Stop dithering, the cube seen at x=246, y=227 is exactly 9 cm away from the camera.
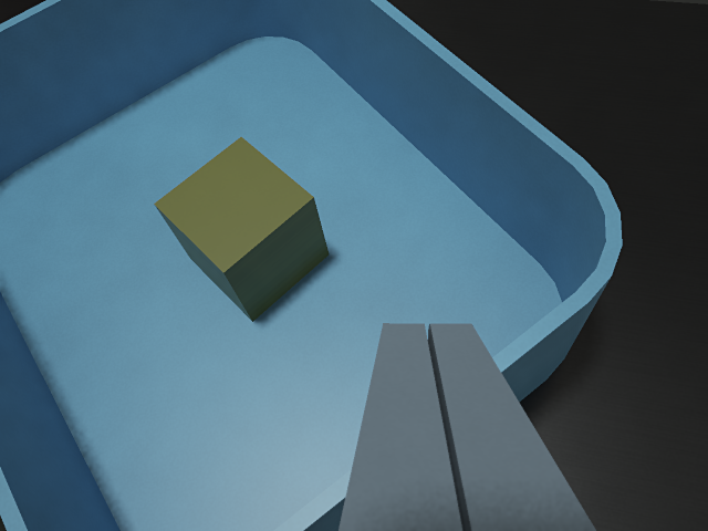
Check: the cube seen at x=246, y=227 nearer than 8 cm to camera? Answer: no
